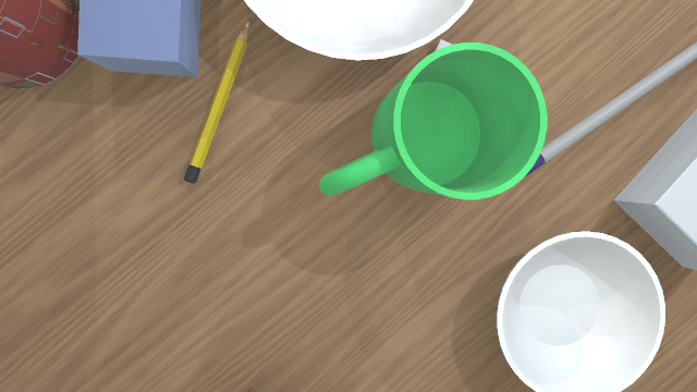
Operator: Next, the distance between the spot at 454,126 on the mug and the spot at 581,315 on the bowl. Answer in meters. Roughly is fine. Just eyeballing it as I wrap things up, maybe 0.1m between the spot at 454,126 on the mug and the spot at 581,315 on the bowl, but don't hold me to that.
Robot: 0.13
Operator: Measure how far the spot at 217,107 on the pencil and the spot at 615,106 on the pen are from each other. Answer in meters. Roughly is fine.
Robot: 0.23
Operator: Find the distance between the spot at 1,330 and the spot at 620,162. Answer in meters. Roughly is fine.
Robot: 0.37
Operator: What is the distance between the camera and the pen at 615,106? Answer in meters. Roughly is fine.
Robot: 0.31
